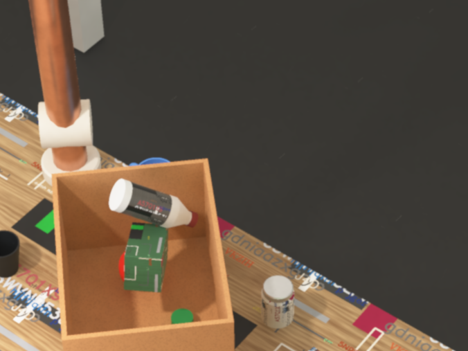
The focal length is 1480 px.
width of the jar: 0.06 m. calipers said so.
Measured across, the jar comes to 0.06 m.
